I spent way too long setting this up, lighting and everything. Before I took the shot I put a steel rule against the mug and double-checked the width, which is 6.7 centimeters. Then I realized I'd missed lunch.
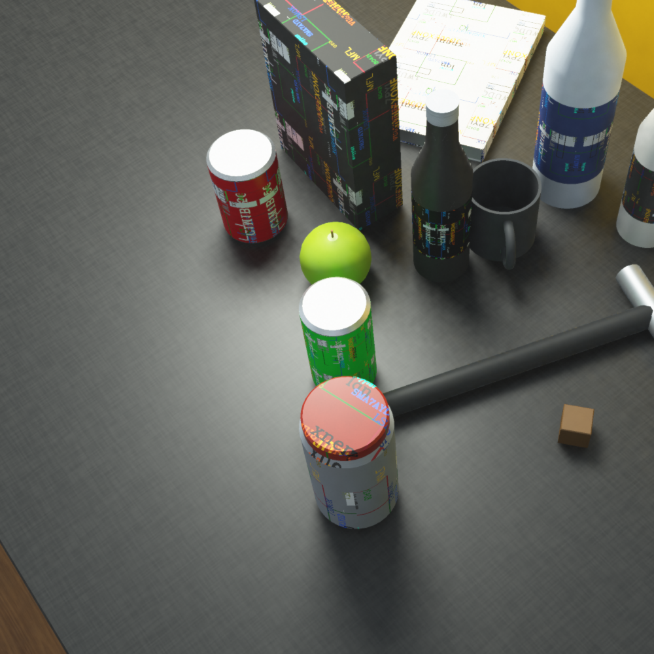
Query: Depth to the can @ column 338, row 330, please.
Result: 86.6 centimeters.
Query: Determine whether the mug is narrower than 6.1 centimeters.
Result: No.
